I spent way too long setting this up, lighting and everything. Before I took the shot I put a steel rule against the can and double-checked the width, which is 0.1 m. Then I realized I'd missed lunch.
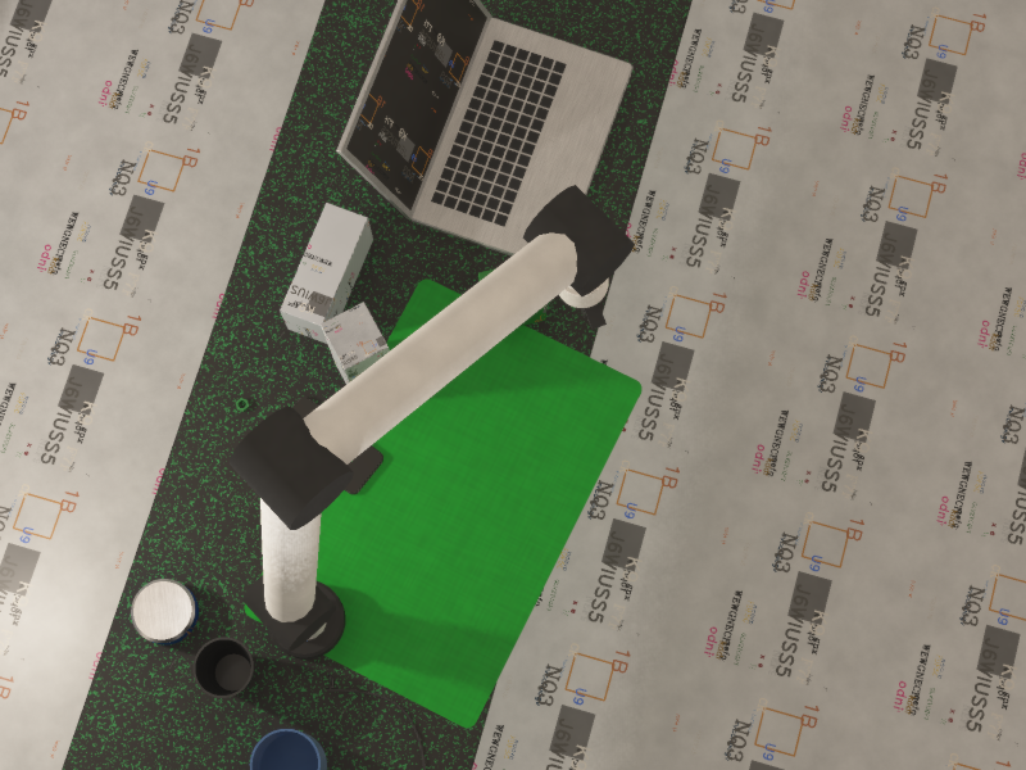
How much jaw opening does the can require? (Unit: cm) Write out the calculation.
Actual size ≈ 10.0 cm (given)
So the width is 10.0 cm.
